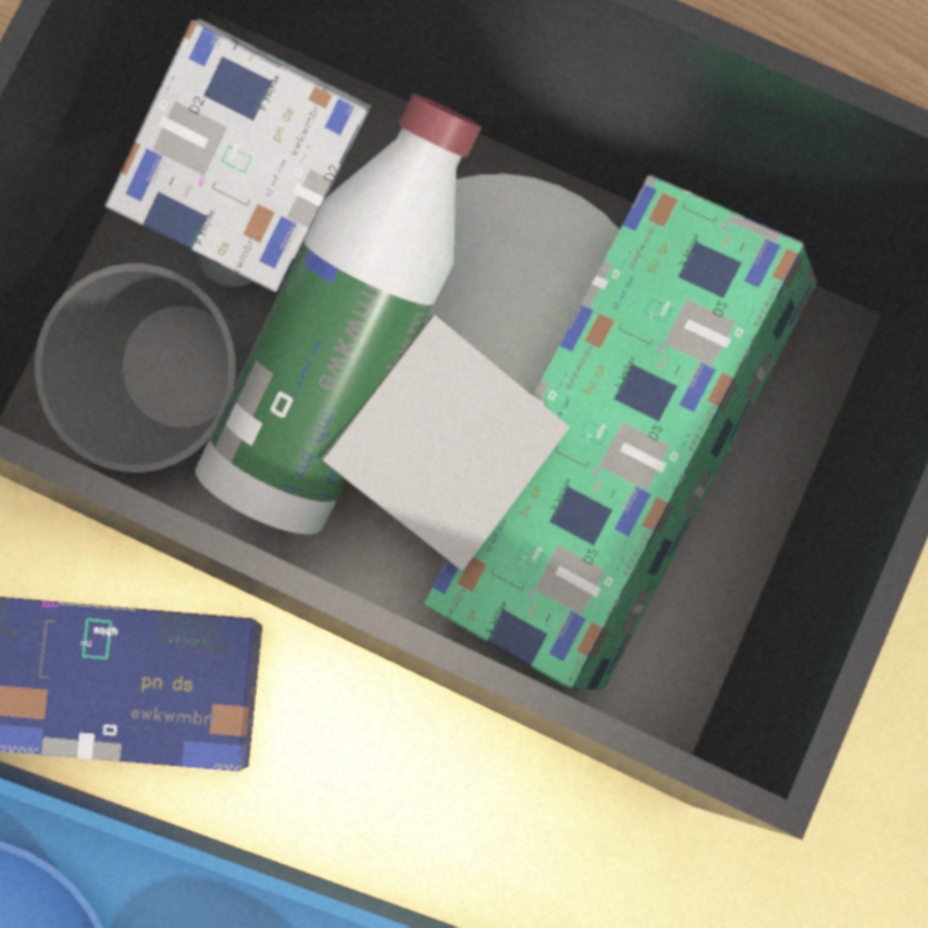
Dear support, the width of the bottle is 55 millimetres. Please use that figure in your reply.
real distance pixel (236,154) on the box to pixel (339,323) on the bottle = 78 millimetres
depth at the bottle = 713 millimetres
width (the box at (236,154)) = 76 millimetres
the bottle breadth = 55 millimetres
